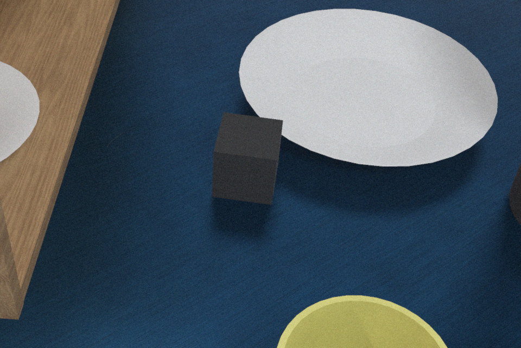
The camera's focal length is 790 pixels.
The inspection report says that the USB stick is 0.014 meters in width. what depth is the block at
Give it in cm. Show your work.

Physical size ~ 4.2 cm
Edges: (213, 153), (278, 162)
Apparent size = sqrt((278 - 213)**2 + (162 - 153)**2) = 66 px
Depth = focal length * physical size / apparent size = 790 * 4.2 / 66 = 50.3 cm
